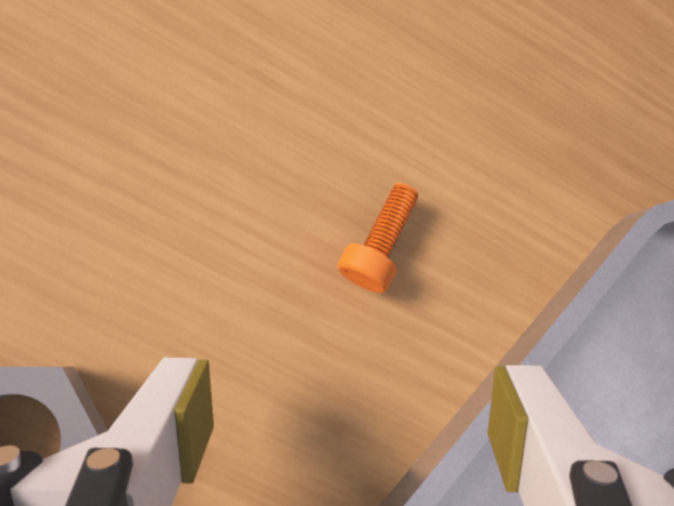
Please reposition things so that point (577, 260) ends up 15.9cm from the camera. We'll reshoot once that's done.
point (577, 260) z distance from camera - 18.8cm
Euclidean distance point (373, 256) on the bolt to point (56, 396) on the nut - 8cm
